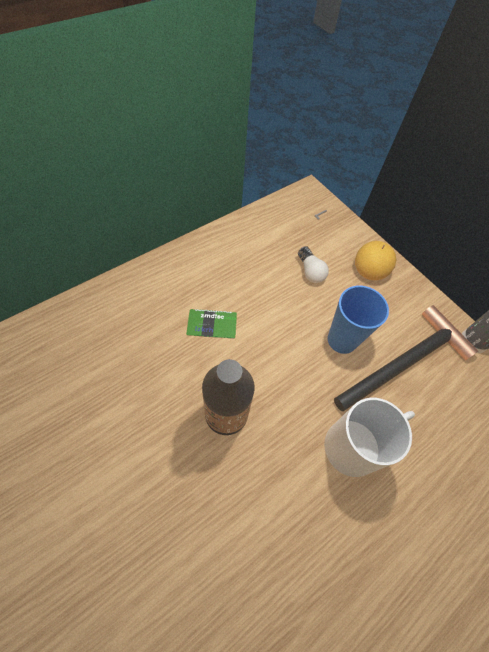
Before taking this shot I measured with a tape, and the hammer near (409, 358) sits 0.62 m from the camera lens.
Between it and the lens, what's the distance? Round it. 0.62 m.
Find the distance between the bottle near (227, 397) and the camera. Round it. 0.45 m.
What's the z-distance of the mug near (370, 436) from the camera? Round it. 0.57 m.
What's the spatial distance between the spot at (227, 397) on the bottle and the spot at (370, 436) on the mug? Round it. 0.26 m.
